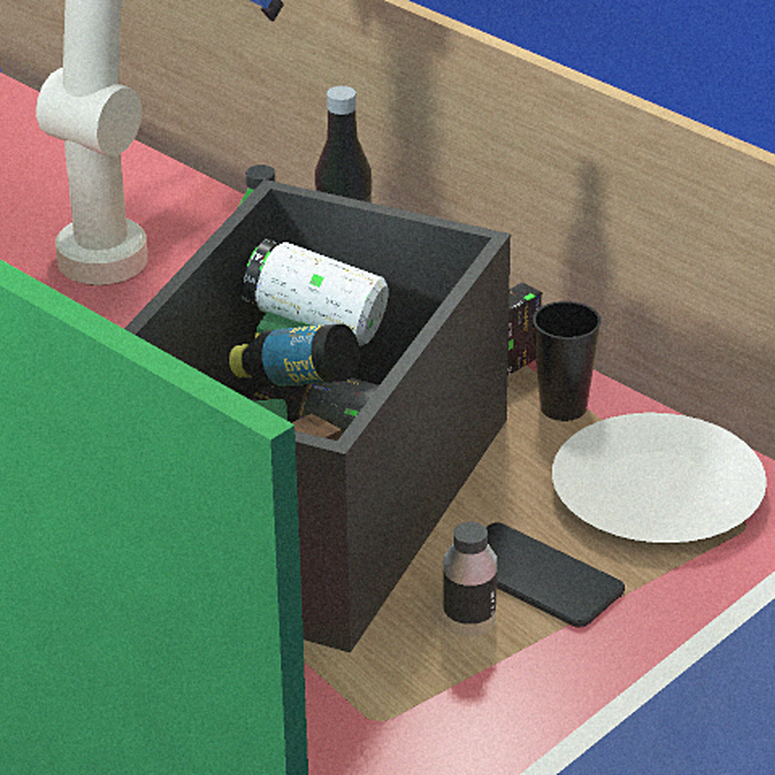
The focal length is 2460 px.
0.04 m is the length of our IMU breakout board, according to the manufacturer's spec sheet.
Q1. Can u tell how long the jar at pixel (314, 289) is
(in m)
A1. 0.13

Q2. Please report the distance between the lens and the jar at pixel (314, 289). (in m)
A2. 2.32

